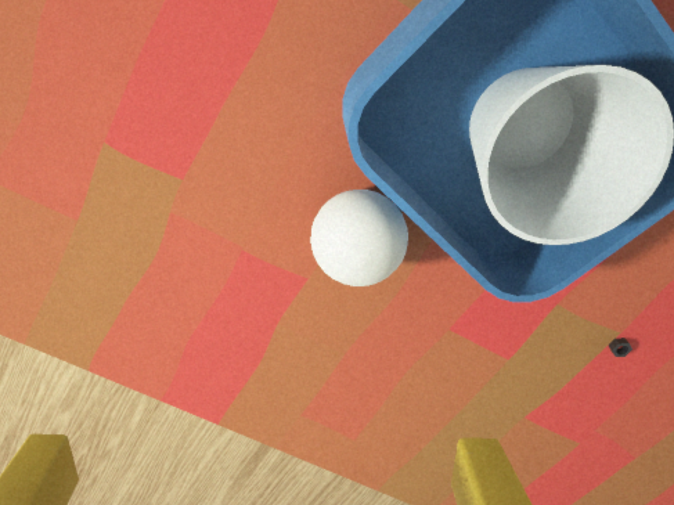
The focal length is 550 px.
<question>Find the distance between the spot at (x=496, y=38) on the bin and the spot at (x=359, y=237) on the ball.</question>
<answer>13.7 centimetres</answer>
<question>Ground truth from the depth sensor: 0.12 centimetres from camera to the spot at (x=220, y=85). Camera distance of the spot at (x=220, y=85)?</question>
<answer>I think there's been a mix-up: it looks like 33 centimetres, not 0.12 centimetres.</answer>
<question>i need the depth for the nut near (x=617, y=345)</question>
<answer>42.6 centimetres</answer>
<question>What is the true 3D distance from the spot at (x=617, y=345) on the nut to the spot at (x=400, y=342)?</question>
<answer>16 centimetres</answer>
